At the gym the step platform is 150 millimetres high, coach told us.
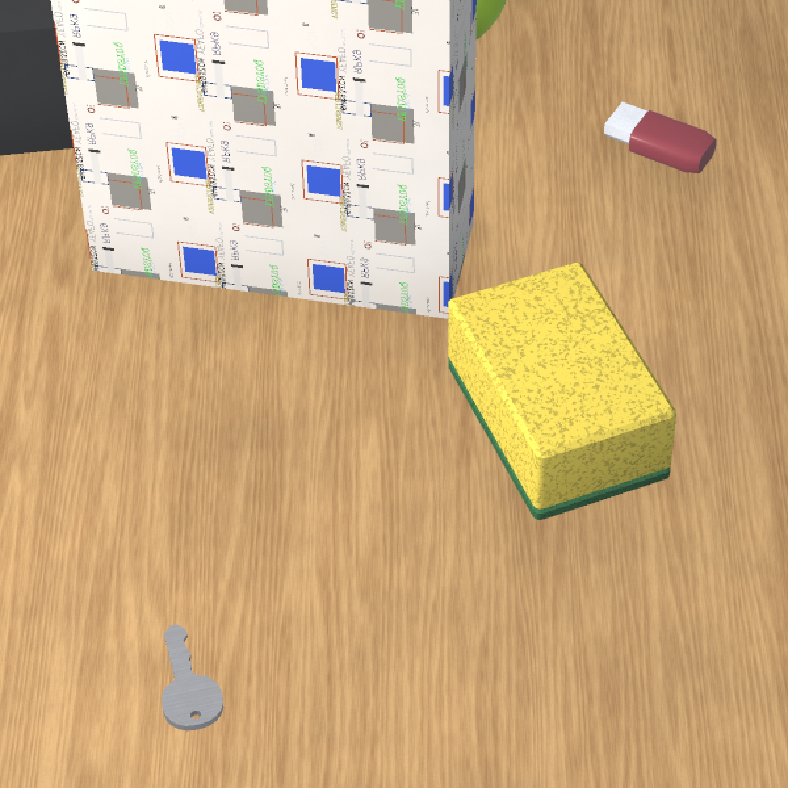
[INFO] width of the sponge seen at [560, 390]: 70 millimetres
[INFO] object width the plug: 22 millimetres
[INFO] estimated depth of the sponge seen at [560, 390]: 956 millimetres
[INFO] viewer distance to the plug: 1100 millimetres
